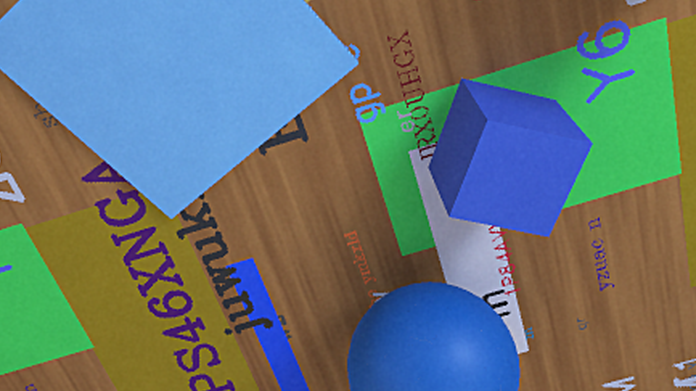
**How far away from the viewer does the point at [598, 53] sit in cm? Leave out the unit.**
25.5

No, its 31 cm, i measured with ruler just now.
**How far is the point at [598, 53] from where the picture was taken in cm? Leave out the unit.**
31

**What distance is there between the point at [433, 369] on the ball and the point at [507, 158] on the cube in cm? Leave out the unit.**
8.2

